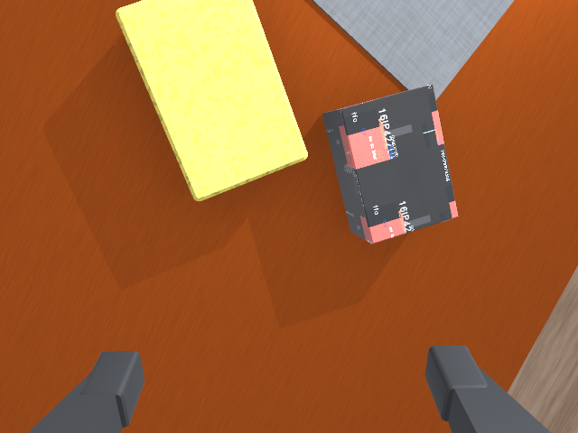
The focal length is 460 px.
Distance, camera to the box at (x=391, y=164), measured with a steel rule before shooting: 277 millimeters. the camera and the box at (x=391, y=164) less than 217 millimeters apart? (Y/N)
N.
